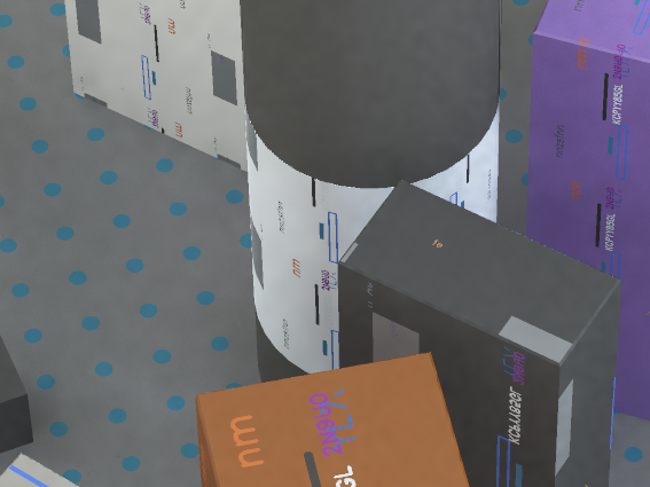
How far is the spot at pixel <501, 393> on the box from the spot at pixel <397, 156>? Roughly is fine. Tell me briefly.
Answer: Close to 0.1m.
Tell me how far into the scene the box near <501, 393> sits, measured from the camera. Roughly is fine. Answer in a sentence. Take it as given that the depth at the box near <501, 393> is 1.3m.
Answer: You said it's 1.3m.
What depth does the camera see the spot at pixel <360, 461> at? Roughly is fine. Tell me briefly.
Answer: Depth: 1.2m.
